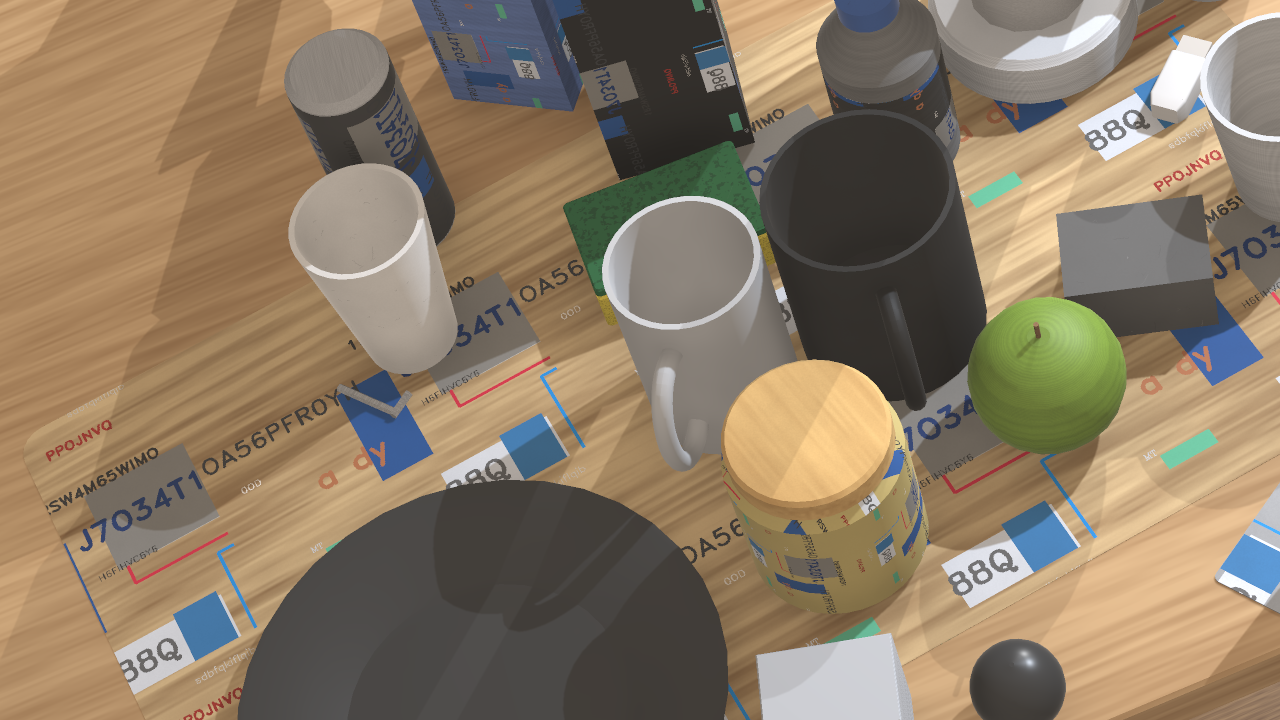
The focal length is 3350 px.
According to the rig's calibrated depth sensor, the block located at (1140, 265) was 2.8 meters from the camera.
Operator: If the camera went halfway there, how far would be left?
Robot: It works out to 1.4 meters.
